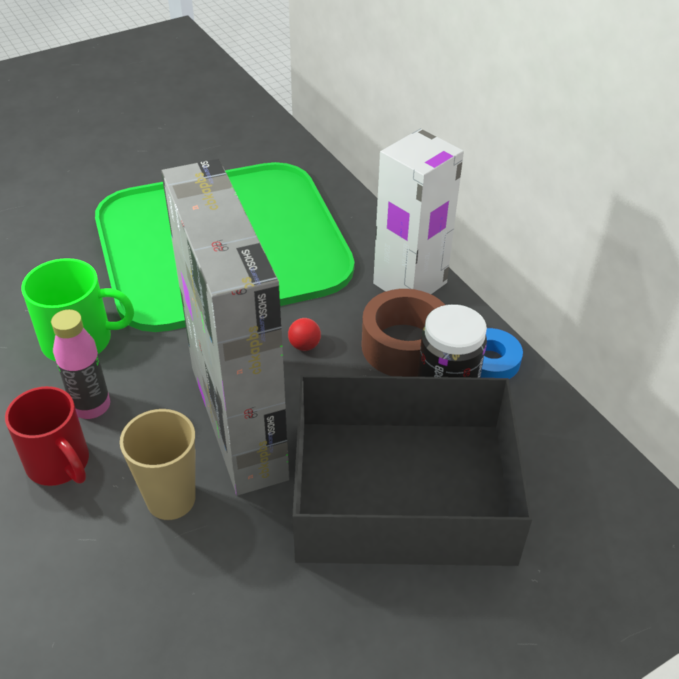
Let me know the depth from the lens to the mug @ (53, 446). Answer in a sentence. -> In camera coordinates, the mug @ (53, 446) has a depth of 89.8 centimetres.
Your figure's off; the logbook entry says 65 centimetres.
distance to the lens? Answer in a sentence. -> Along the camera's viewing axis, the mug @ (53, 446) is 65 centimetres out.
